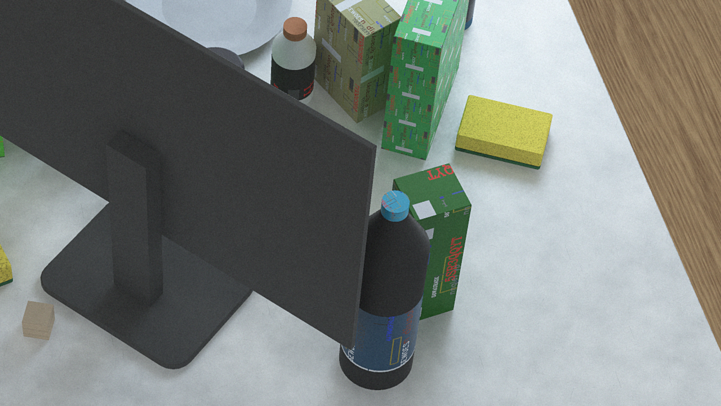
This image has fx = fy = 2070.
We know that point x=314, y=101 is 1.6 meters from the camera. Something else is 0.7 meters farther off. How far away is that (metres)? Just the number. 2.3
